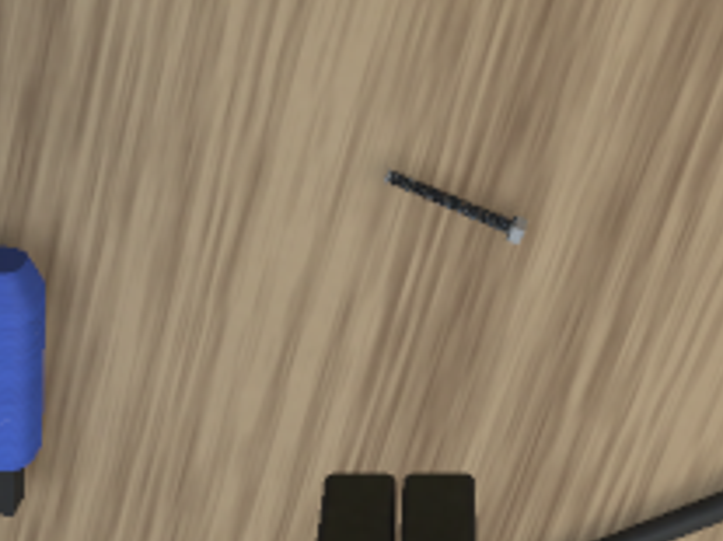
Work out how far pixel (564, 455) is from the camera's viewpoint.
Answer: ~282mm
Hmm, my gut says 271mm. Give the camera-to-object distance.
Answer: ~282mm
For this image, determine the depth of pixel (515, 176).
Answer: ~255mm
